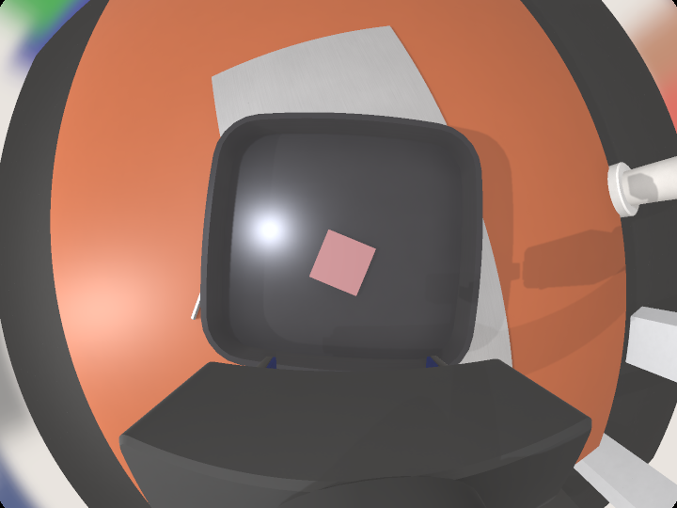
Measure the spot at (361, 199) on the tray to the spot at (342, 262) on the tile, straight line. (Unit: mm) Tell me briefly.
Close to 64 mm.
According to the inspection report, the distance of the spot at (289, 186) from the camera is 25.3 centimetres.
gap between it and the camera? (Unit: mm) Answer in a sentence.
The depth is 253 mm.
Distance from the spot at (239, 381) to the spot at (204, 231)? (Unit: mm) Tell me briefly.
176 mm
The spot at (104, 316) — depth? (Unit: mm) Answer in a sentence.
The depth is 267 mm.
